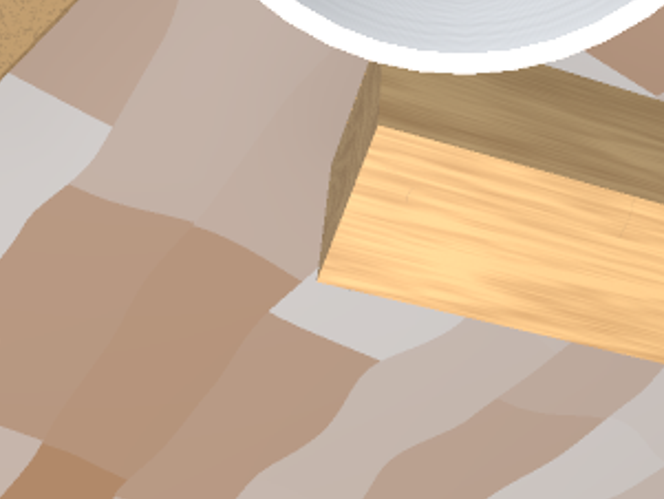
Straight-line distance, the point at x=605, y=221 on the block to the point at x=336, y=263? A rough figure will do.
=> 0.07 m
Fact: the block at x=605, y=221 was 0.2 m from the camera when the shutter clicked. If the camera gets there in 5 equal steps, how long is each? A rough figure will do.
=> 0.04 m
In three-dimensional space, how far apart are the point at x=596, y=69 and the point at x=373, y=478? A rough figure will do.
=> 0.2 m
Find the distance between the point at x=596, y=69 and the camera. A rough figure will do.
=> 0.22 m
